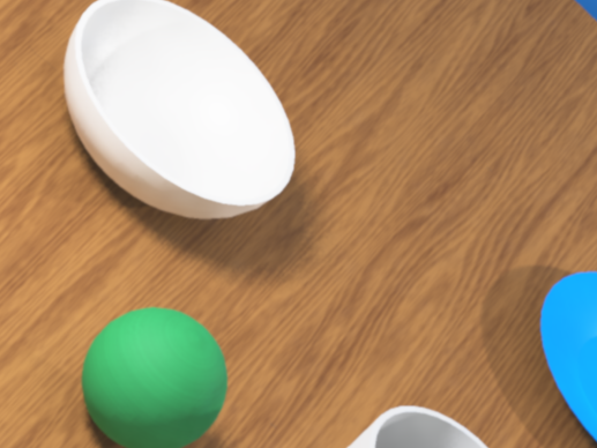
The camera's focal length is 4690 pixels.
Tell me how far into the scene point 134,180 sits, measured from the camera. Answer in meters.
2.24 m.
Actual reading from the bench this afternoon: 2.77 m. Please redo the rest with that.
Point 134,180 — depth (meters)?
2.77 m.
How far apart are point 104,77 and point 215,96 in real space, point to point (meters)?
0.07 m.
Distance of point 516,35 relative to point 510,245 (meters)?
0.22 m.
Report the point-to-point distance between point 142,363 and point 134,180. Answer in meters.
0.19 m.
